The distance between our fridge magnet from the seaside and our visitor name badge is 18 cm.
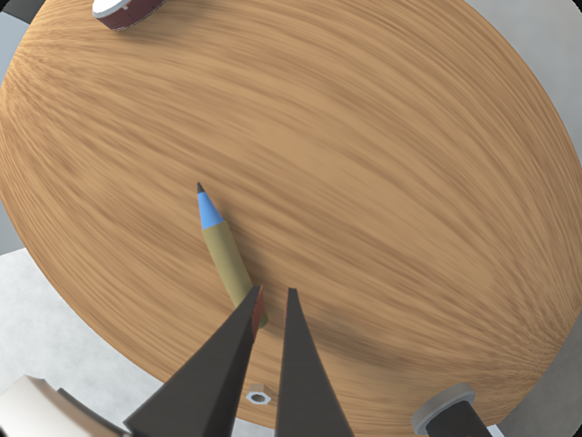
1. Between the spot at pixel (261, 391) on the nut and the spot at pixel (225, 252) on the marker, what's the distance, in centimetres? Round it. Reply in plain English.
13 cm
